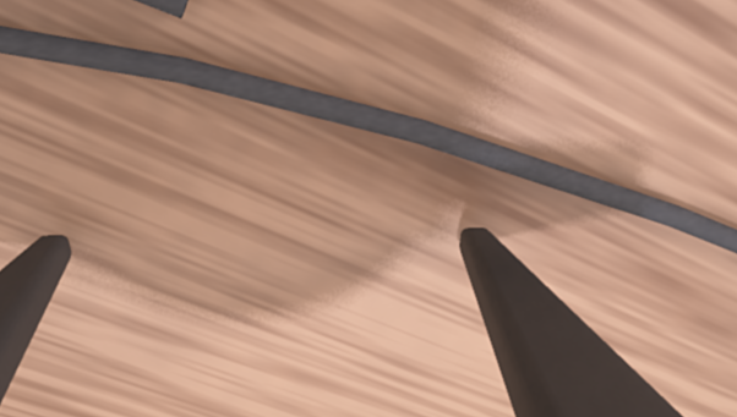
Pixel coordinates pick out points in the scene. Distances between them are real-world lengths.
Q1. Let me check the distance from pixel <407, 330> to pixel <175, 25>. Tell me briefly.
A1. ~9.2 cm

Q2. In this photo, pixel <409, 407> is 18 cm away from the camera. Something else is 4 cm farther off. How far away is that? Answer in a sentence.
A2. It works out to 22 cm.

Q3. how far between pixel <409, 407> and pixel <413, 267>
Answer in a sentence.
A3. It comes to 4.9 cm.

